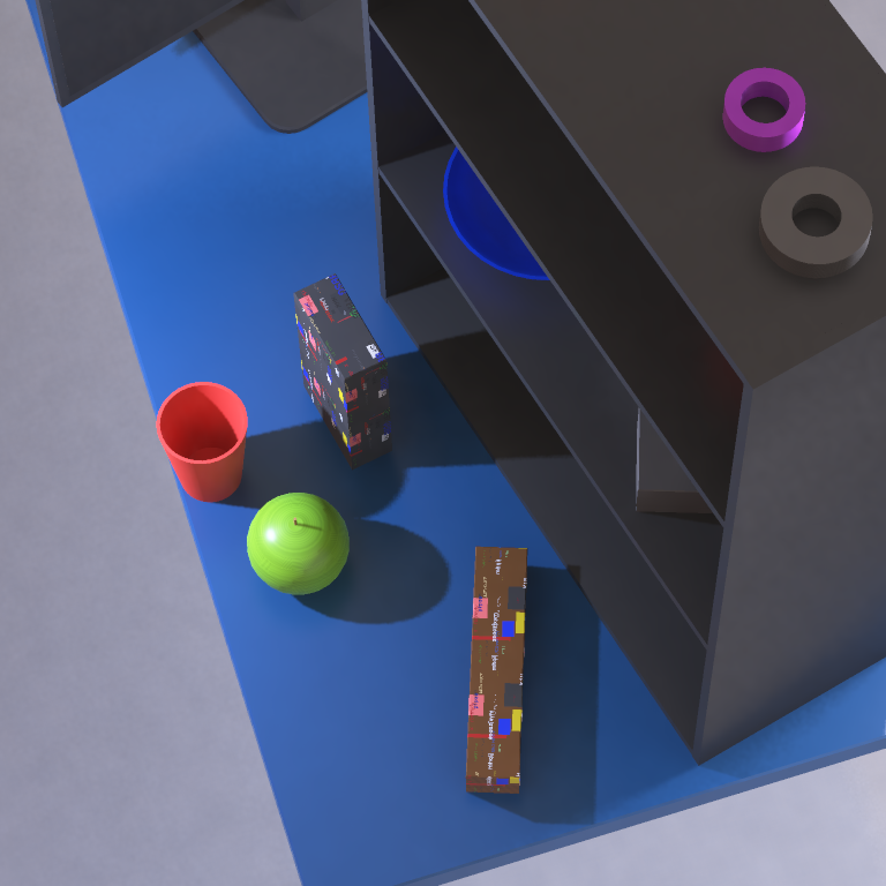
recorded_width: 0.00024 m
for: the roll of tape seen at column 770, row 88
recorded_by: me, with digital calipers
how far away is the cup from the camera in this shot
2.94 m
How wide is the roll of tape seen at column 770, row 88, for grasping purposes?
About 0.05 m, going by the photo. Is 0.00024 m a typo?
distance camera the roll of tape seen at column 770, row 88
2.3 m
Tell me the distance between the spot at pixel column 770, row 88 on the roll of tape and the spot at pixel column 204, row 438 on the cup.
0.8 m
